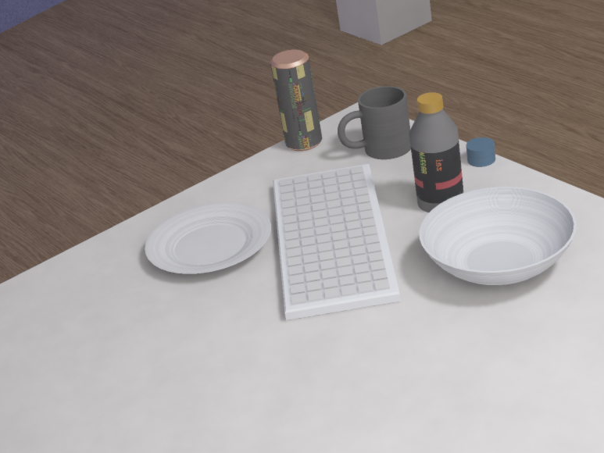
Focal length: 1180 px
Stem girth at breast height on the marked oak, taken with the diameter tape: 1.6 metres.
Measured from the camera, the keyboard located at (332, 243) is 1.41 metres away.
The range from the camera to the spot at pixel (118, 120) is 3.84 metres.
